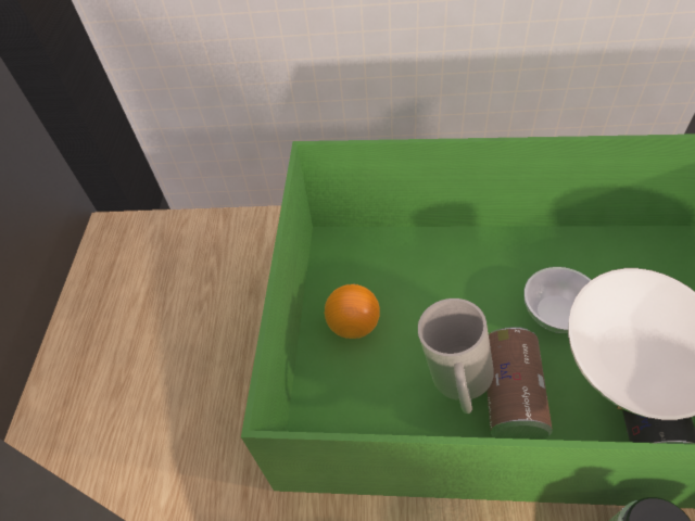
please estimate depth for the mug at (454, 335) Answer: About 67.7cm from the camera.
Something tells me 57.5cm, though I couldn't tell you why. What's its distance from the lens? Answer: Maybe 67.7cm.
